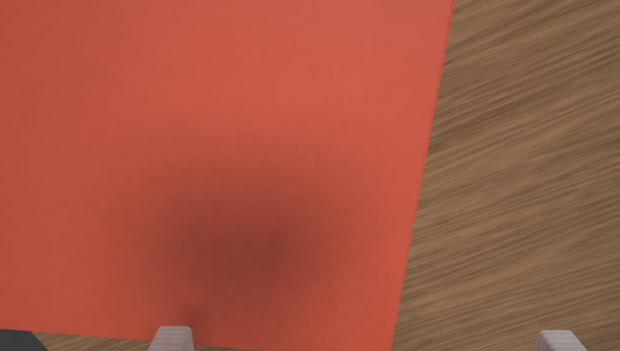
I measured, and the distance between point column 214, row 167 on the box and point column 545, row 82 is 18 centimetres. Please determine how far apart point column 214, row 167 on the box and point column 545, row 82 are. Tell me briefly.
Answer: It comes to 18 centimetres.
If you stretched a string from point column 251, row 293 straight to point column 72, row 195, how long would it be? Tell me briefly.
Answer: 5.9 centimetres
